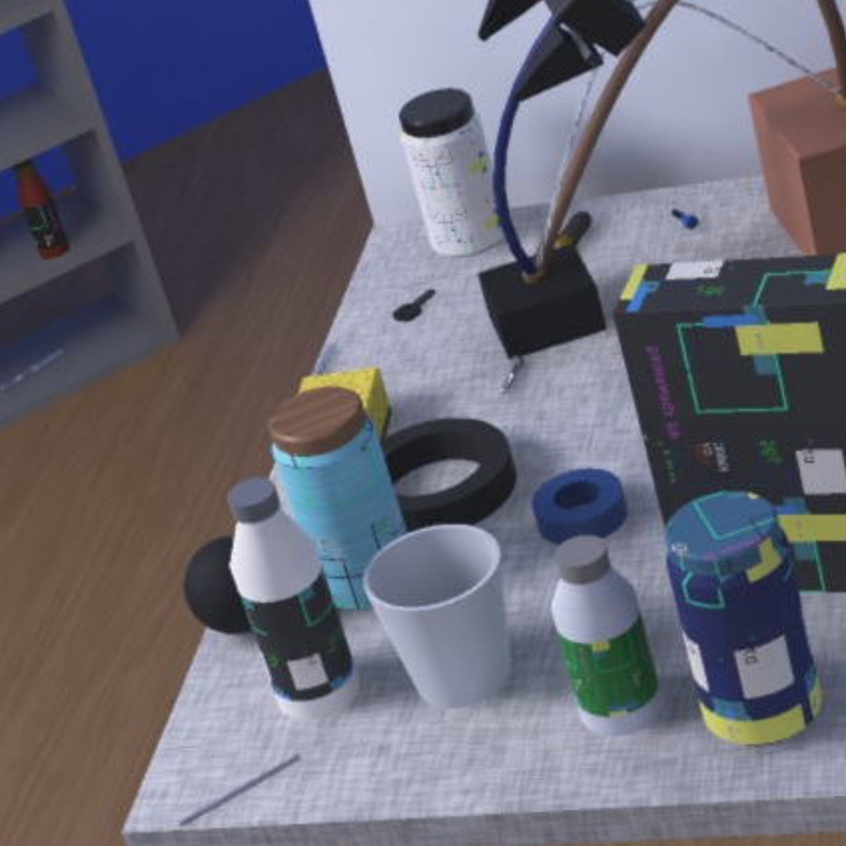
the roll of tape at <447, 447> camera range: 1.81 m
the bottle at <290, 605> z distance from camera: 1.56 m
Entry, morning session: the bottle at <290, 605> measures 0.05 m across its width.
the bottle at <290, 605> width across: 0.05 m
